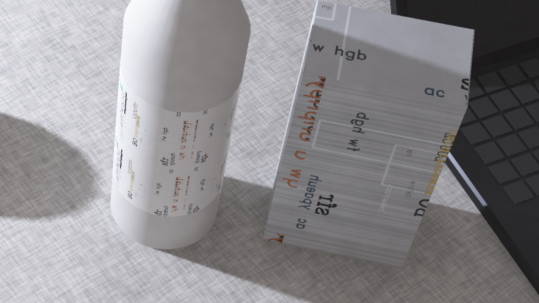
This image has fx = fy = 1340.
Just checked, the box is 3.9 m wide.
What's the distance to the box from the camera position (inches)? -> 32.2 inches
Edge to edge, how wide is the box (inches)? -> That 3.9 m doesn't fit this picture. I'd estimate 3.9 inches.
